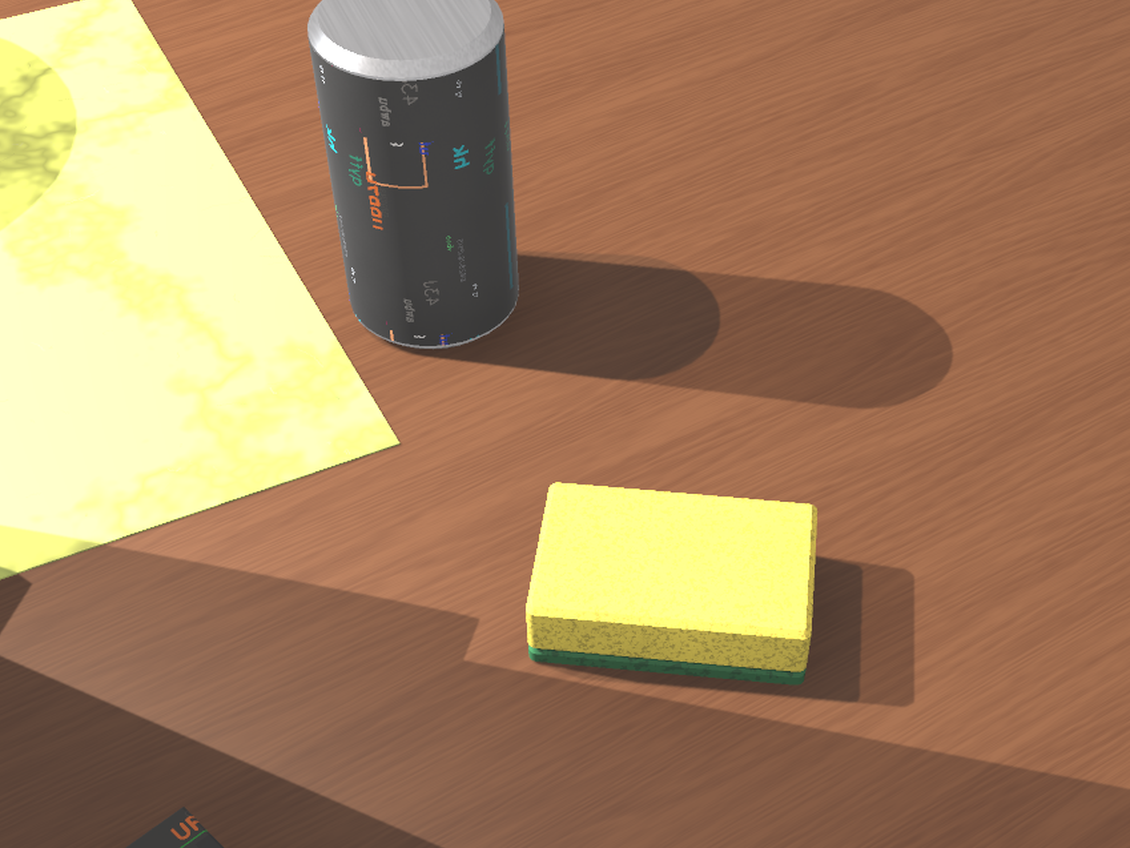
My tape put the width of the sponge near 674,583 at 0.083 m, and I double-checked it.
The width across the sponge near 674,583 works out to 0.083 m.
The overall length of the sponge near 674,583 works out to 0.118 m.
